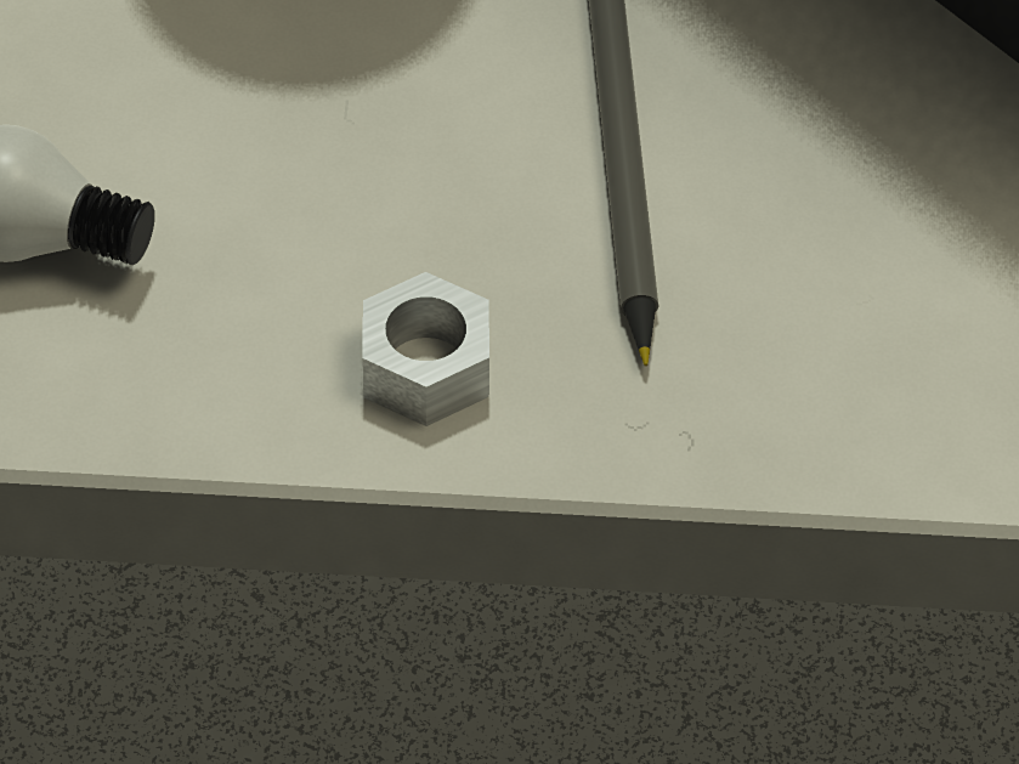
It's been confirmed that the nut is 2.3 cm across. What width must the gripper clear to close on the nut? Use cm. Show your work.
Physical size = 2.3 cm (given)
So the width is 2.3 cm.
